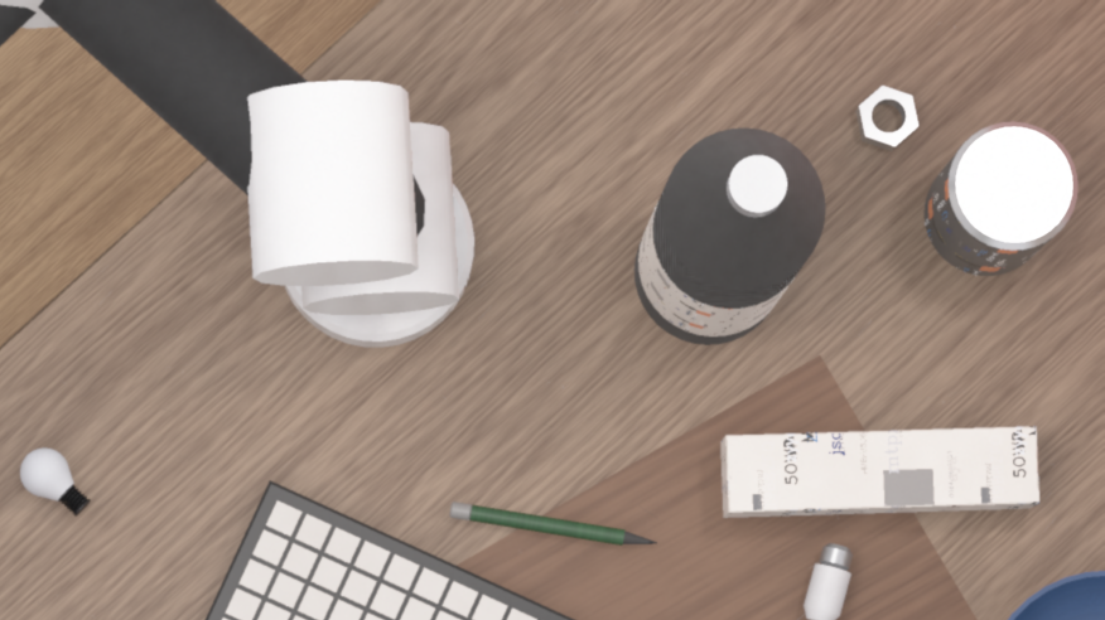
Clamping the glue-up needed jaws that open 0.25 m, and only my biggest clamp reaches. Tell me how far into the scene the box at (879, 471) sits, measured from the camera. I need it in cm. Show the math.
Real size ≈ 18.4 cm
Edges: (721, 476), (1036, 467)
Size in the image = √((1036 - 721)² + (476 - 467)²) = 315 px
Focal length ≈ 4160 px
Distance from the camera = focal length × real size / size in the image = 4160 × 18.4 / 315 = 243.0 cm
